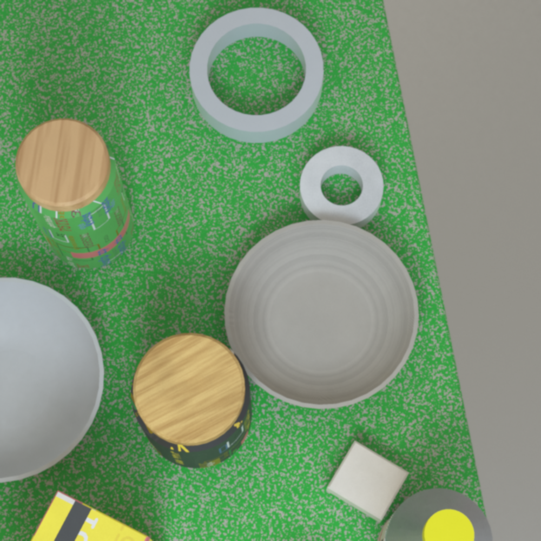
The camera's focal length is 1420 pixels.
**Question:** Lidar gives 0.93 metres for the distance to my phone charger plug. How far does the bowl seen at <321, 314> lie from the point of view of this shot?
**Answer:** Around 1.06 metres.

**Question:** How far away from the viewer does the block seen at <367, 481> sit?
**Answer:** 1.01 metres, roughly.

